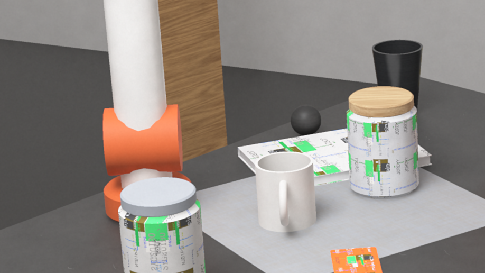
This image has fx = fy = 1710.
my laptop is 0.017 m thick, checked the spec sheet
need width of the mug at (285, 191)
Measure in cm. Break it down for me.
Distance from the camera: about 206.3 cm
Edge pixels: (257, 193), (314, 190)
Apparent size = sqrt((314 - 257)^2 + (193 - 190)^2) = 57 px
Actual size = distance from the camera * apparent size / focal length = 206.3 * 57 / 1710 = 6.9 cm
